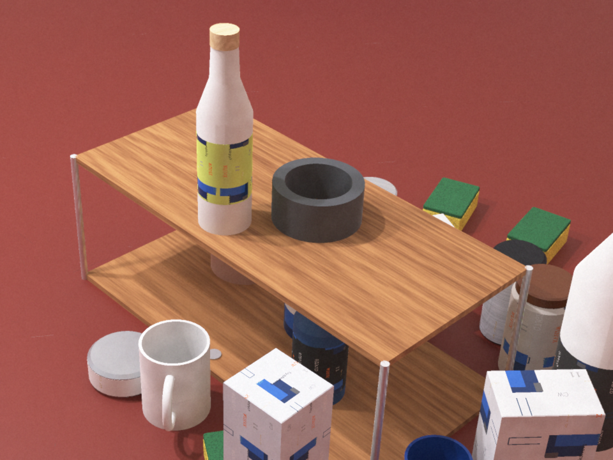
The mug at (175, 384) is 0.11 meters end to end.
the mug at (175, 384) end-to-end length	0.11 meters.
